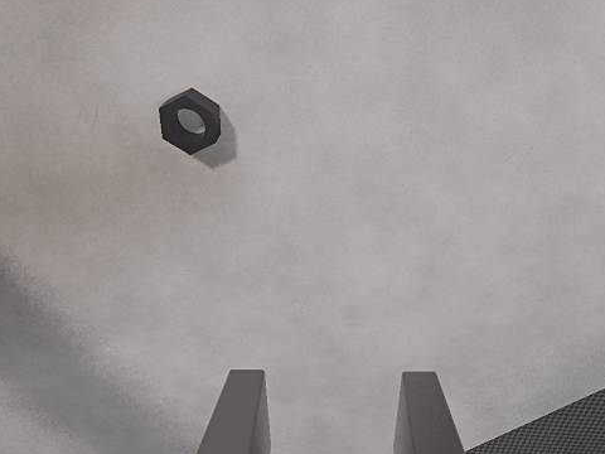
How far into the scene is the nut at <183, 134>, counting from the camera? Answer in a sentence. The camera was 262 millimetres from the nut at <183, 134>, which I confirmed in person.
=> The camera sees the nut at <183, 134> at a depth of 262 millimetres.
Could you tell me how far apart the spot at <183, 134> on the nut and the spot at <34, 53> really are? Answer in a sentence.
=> As the crow flies, the spot at <183, 134> on the nut to the spot at <34, 53> is 74 millimetres.
